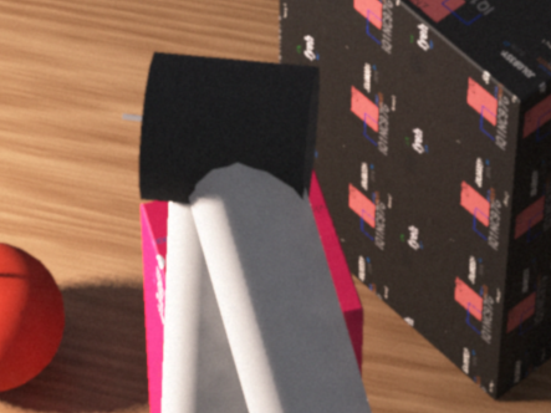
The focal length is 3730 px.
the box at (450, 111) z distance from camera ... 1.57 metres
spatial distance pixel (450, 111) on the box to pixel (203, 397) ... 0.28 metres
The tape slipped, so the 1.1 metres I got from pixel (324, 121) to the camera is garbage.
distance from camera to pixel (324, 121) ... 1.66 metres
